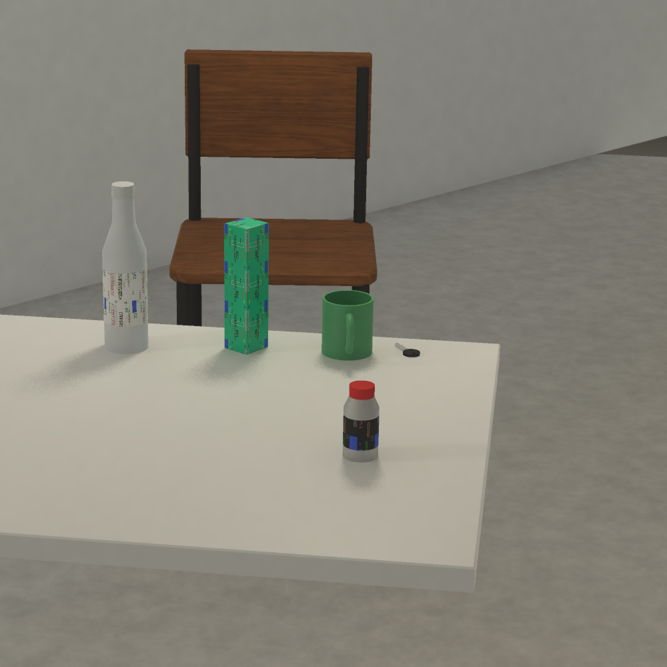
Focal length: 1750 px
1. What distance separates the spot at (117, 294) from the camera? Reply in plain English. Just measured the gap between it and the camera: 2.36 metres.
The answer is 2.36 metres.
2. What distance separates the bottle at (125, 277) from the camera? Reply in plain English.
2.35 metres.
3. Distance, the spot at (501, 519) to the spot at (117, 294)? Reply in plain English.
Straight line: 1.48 metres.
